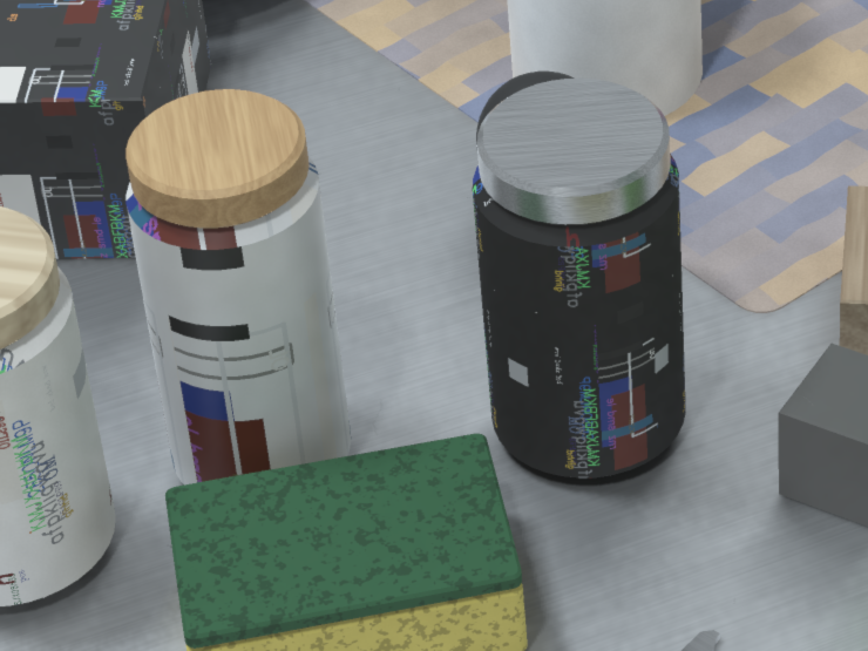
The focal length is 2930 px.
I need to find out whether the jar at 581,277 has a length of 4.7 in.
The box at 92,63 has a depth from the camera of 41.4 in.
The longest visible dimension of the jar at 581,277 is 5.3 in.
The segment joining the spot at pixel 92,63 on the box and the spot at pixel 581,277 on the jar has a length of 9.2 in.
